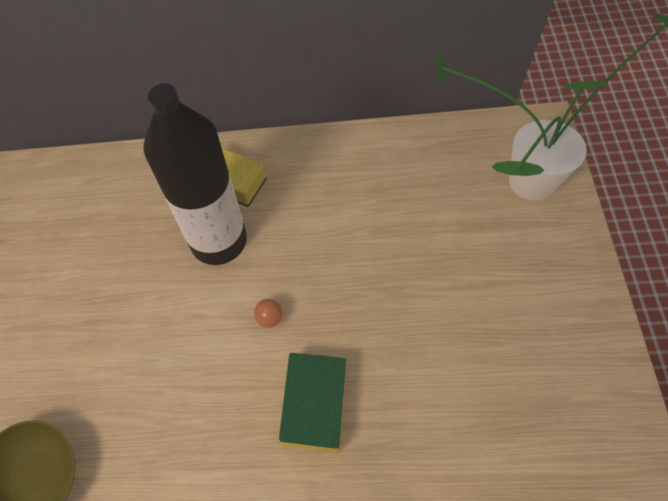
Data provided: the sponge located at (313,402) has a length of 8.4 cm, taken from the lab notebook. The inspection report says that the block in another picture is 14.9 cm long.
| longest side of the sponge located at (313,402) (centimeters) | 8.4 |
